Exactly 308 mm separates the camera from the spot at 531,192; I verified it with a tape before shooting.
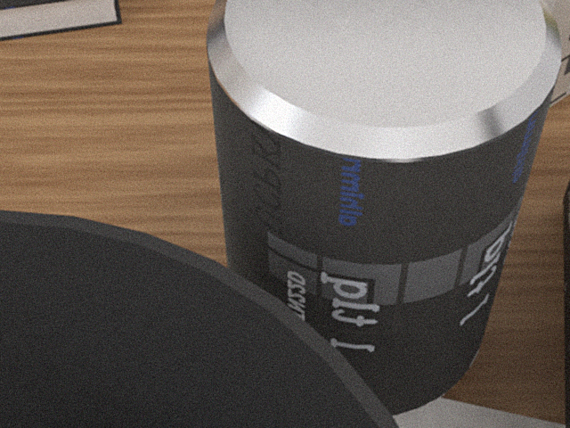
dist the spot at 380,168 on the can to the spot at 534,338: 122 mm.
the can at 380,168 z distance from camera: 173 mm.
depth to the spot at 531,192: 308 mm.
